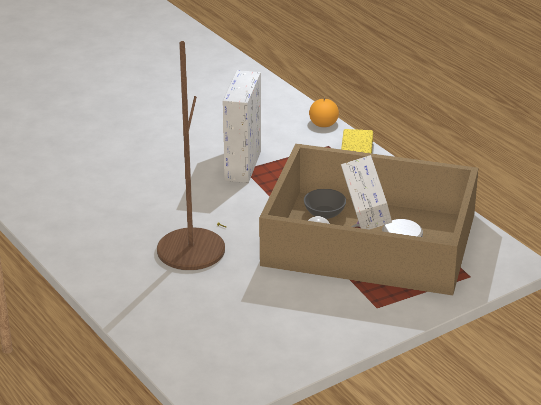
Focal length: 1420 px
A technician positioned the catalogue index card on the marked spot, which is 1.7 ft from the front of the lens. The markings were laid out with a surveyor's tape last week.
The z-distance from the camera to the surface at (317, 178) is 10.2 ft.
